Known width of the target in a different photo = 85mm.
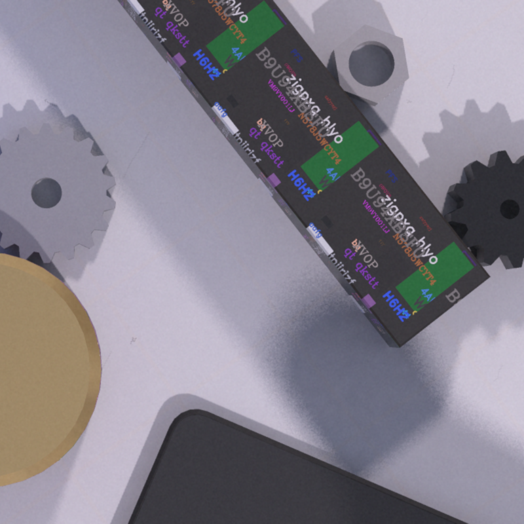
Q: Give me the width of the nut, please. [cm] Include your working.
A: Distance from the camera ≈ 94.8 cm
Edges: (342, 87), (402, 38)
Size in the image = √((402 - 342)² + (87 - 38)²) = 77 px
Focal length ≈ 2580 px
Actual size = distance from the camera × size in the image / focal length = 94.8 × 77 / 2580 = 2.8 cm
